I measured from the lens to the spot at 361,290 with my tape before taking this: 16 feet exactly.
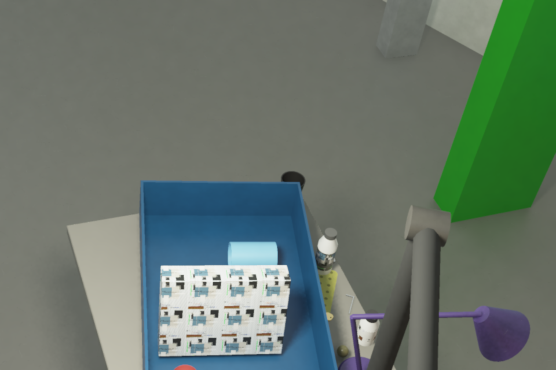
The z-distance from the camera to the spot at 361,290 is 16 feet.
